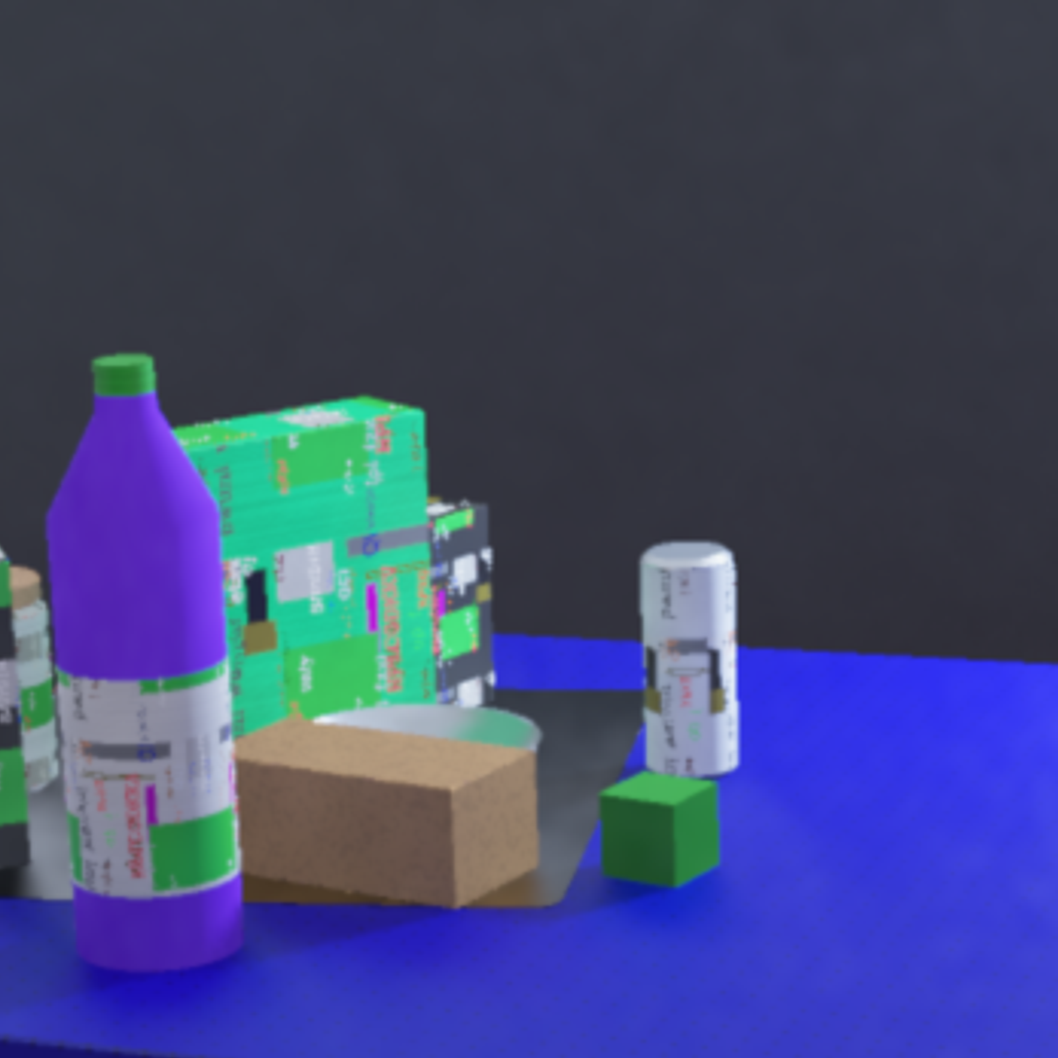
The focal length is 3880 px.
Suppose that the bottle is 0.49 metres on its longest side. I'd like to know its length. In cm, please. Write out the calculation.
Actual size = 49.0 cm (your figure)
So the length is 49.0 cm.
